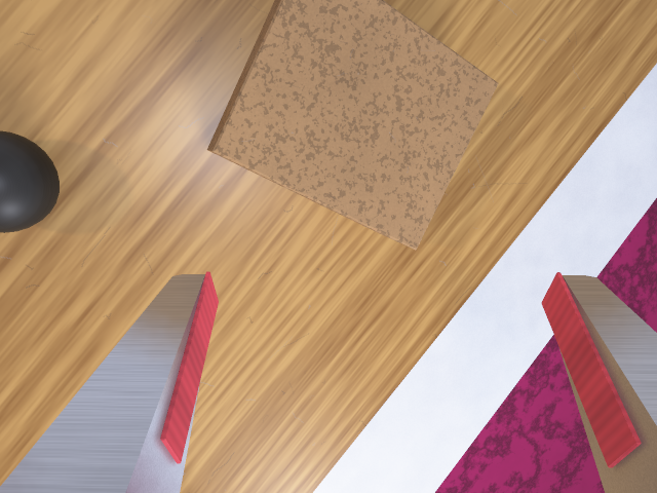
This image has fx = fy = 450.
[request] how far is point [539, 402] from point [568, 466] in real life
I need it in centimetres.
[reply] 27.9
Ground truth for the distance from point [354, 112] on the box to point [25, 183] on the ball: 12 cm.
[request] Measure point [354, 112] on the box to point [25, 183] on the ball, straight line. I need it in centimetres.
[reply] 12
